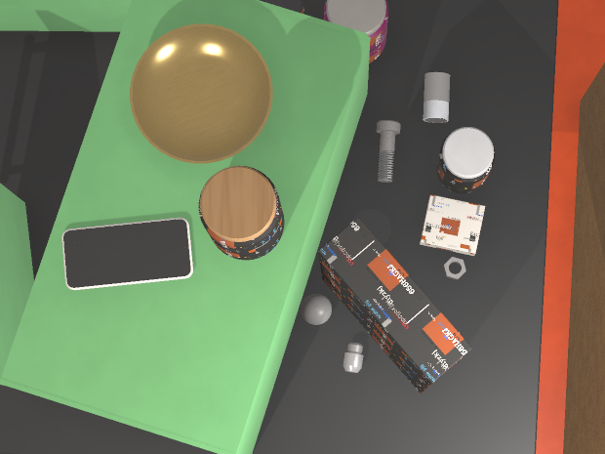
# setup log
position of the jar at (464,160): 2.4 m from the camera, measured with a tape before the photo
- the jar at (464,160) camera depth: 2.4 m
